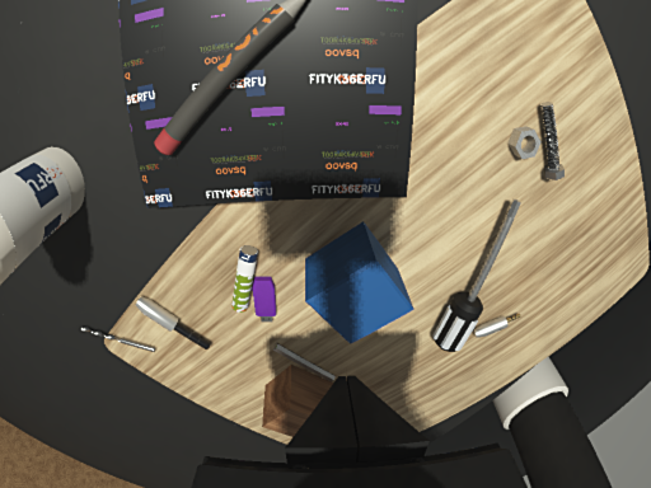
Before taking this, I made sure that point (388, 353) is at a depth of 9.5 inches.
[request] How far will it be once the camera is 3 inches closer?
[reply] That comes to 6.5 inches.
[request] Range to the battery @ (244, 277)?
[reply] 7.2 inches.
